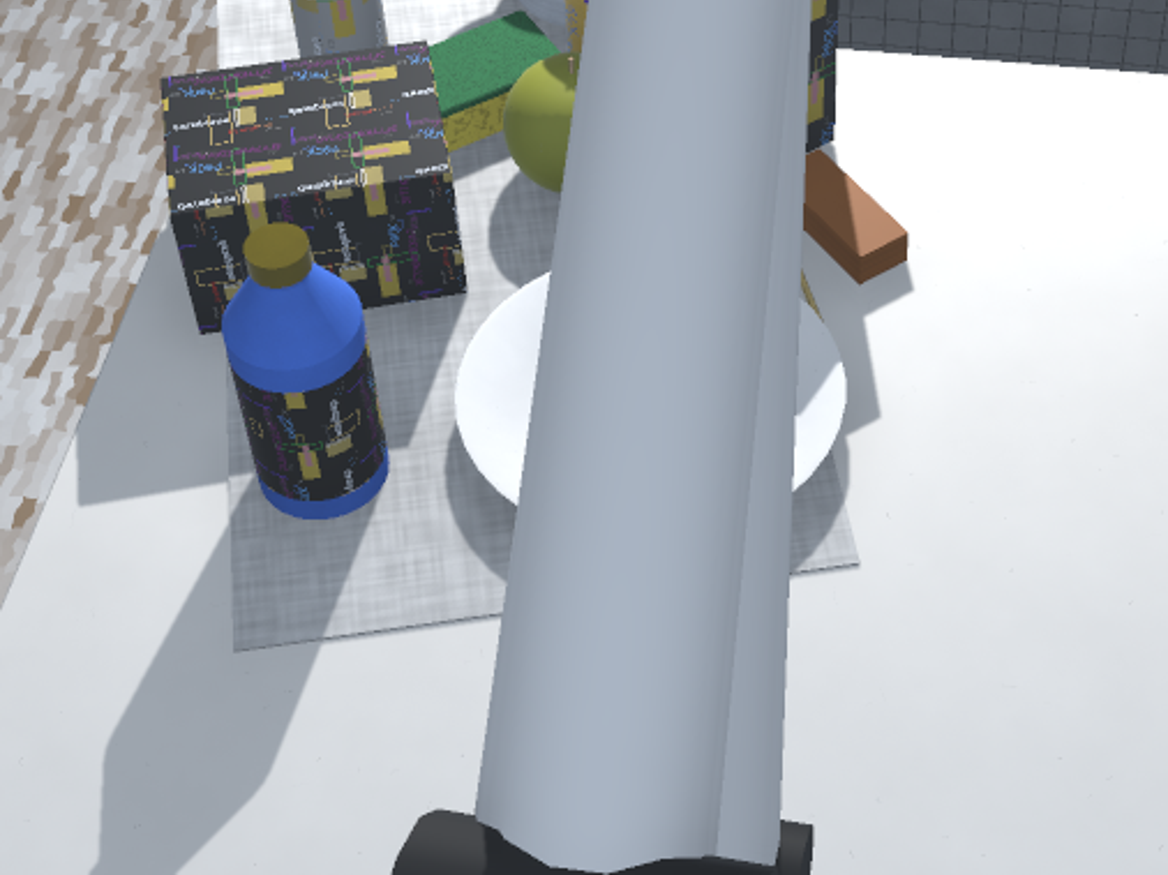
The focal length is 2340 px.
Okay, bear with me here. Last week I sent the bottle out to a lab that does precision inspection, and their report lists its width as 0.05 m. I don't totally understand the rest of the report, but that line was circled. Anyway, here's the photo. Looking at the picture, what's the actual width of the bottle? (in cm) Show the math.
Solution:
Real size ~ 5.0 cm, as given
No estimate is needed, so the answer is 5.0 cm.
